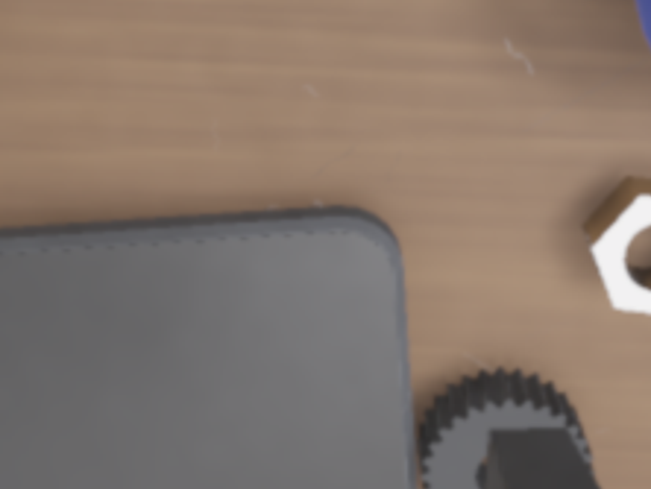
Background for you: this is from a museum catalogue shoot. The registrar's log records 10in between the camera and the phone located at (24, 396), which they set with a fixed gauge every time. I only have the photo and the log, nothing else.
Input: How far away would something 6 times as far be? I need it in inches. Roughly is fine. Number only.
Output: 60
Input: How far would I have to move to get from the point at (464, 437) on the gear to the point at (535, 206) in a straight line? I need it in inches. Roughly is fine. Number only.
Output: 2
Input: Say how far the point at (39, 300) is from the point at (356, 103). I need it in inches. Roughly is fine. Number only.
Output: 3
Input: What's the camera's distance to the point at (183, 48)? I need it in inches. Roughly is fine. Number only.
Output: 9
